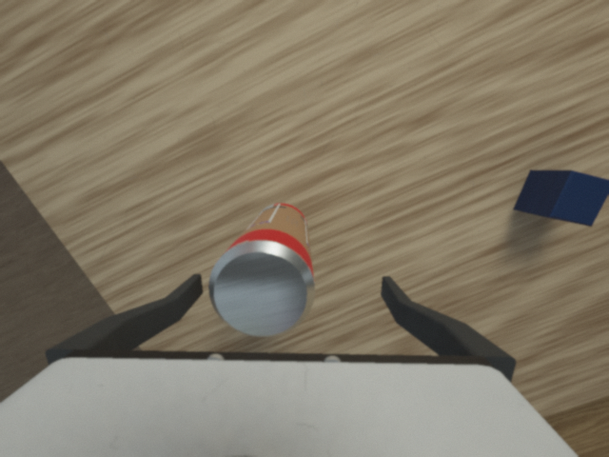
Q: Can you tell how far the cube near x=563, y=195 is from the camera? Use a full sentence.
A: The cube near x=563, y=195 sits 20.3 cm from the camera.
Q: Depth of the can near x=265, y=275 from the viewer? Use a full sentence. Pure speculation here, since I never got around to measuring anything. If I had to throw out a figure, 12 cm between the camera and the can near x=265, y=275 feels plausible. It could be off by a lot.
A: The can near x=265, y=275 is at a depth of 11.5 cm.
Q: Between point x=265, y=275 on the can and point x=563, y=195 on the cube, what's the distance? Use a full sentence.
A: Measured point to point, point x=265, y=275 on the can and point x=563, y=195 on the cube are 25.5 cm apart.
